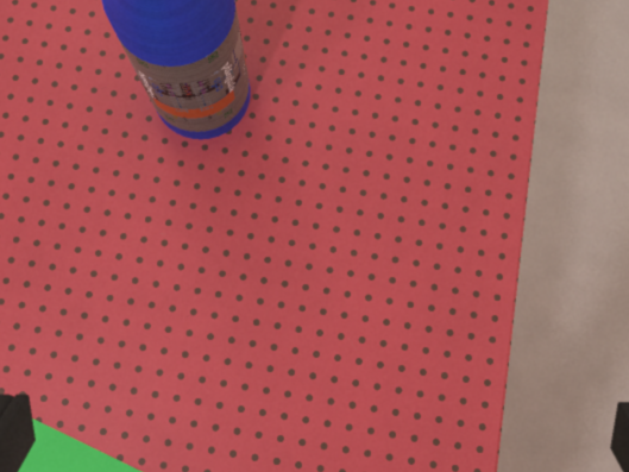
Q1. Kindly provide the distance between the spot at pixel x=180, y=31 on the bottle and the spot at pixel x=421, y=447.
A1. 26.1cm

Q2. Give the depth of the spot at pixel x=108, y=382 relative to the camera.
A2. 45.1cm

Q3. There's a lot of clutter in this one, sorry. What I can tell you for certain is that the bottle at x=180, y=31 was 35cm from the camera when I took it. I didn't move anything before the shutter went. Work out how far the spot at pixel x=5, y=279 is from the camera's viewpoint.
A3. 46.7cm

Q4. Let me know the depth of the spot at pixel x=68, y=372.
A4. 45.7cm

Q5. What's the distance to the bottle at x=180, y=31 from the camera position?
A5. 35cm

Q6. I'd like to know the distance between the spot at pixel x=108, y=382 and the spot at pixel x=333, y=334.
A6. 13.3cm

